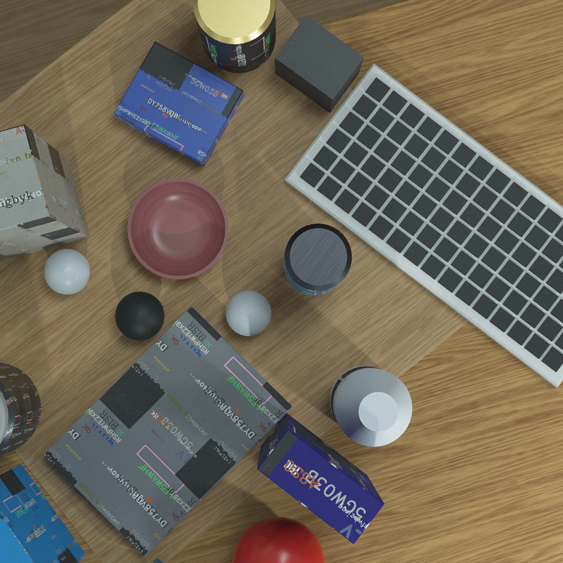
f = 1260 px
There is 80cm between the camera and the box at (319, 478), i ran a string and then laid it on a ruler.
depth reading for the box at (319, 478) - 80cm
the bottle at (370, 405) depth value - 82.8cm
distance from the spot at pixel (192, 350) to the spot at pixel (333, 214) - 14.8cm
